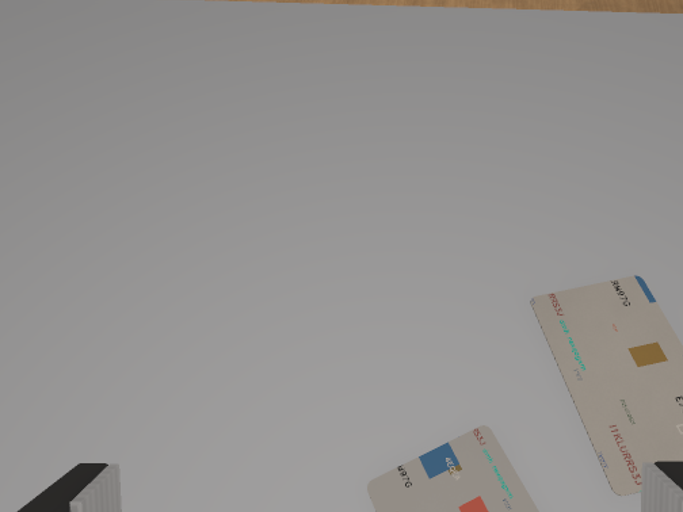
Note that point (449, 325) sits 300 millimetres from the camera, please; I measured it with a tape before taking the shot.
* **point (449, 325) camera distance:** 300 millimetres
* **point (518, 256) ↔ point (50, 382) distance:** 280 millimetres
